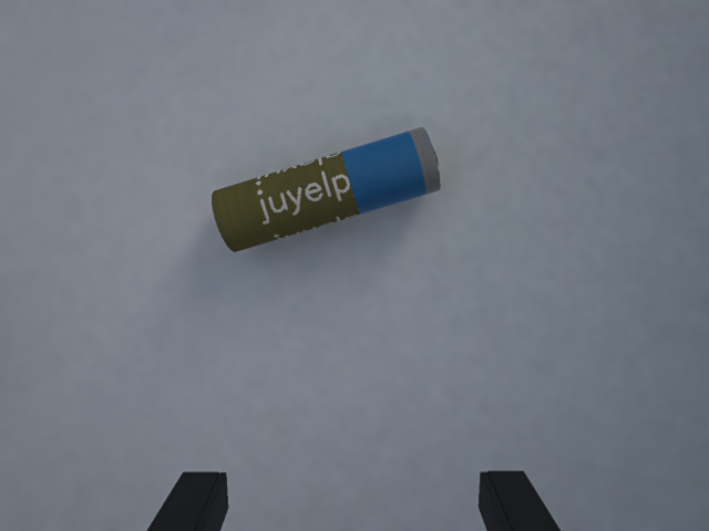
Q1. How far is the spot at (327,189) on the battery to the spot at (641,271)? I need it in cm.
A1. 11.7

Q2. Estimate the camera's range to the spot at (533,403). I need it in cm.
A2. 19

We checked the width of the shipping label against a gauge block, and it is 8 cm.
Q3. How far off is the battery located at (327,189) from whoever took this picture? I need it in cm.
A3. 15.2

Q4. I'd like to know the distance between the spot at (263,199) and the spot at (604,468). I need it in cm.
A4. 16.6

